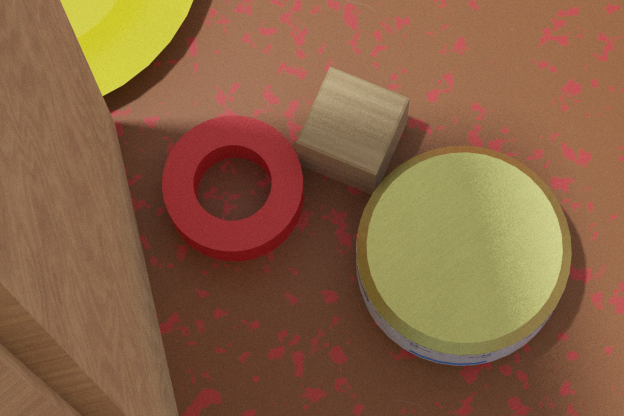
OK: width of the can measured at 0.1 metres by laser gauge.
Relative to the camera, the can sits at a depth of 0.82 metres.
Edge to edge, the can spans 0.1 metres.
